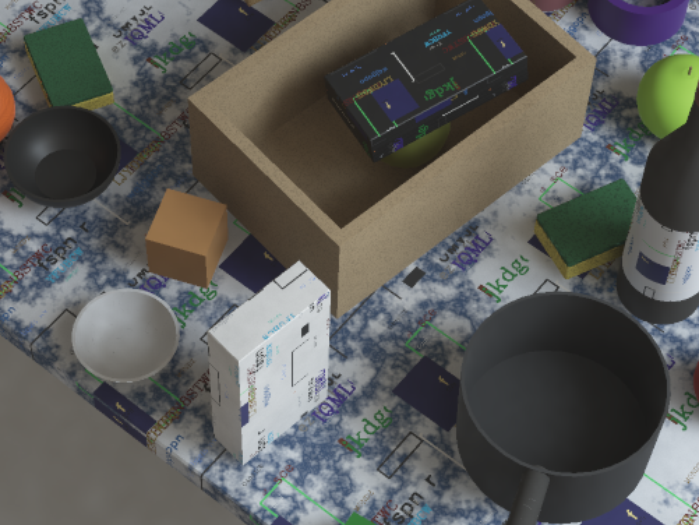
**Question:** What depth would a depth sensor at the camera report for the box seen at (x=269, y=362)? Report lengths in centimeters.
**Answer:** 167 centimeters

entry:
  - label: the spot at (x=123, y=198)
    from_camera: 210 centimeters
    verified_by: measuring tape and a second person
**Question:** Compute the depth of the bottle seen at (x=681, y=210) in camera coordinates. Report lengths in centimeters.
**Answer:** 187 centimeters

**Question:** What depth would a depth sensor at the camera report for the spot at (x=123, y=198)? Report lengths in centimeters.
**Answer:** 210 centimeters

